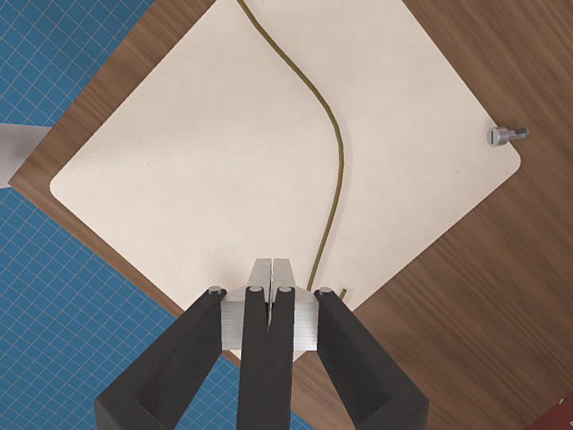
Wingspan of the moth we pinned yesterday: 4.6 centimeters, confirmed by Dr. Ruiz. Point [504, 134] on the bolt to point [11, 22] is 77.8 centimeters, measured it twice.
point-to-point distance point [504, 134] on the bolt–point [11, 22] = 77.8 centimeters
